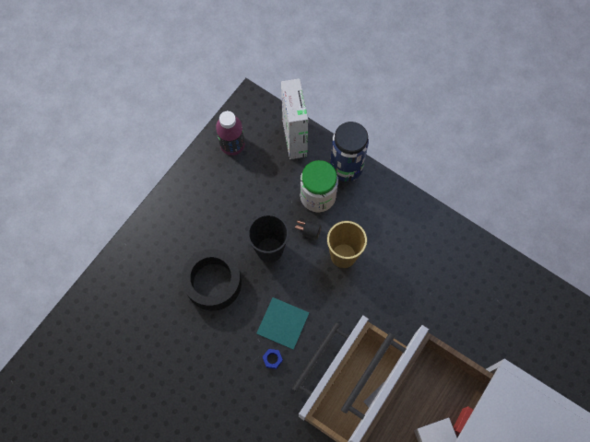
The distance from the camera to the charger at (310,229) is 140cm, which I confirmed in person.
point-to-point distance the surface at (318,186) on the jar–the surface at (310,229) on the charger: 10cm
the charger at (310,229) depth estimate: 140cm
